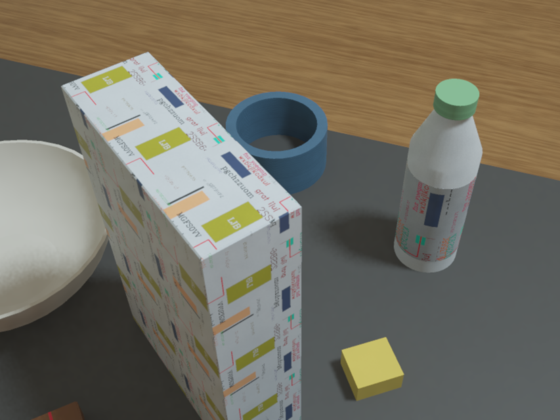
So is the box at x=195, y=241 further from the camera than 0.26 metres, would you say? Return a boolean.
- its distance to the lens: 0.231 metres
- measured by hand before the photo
false
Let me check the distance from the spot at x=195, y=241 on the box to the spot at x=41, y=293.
0.229 metres
